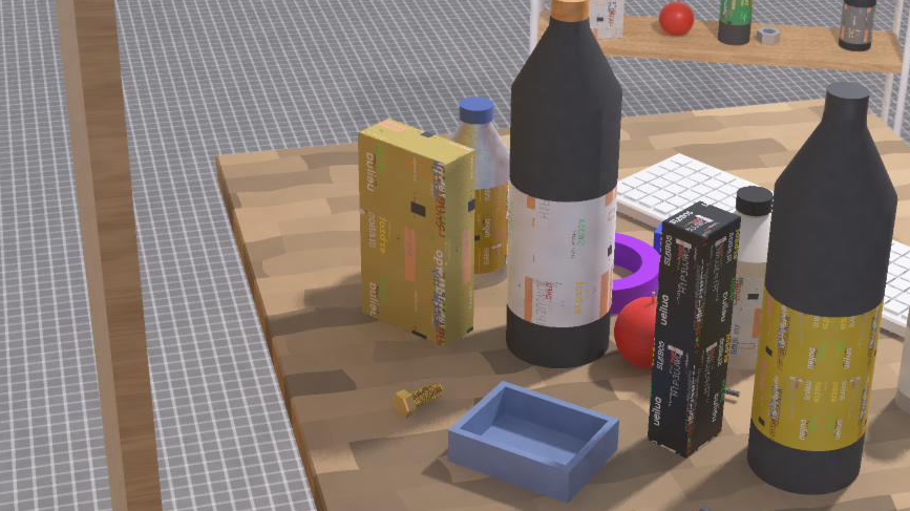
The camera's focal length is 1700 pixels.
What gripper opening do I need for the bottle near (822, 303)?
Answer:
roughly 0.086m
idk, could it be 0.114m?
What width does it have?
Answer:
roughly 0.086m
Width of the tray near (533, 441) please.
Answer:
roughly 0.113m
